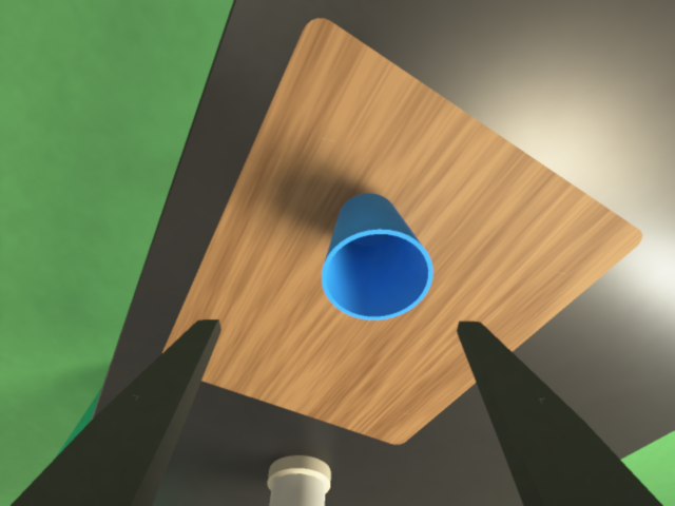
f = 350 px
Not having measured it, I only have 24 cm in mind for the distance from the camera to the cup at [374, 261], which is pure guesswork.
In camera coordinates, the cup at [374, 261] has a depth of 29.2 cm.
